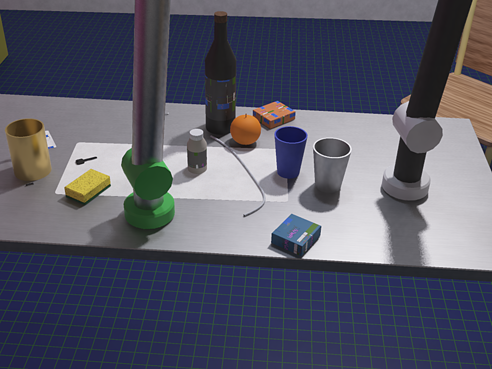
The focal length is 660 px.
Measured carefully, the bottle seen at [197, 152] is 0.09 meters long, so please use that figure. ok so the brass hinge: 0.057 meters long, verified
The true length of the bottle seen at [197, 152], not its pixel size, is 0.09 meters.
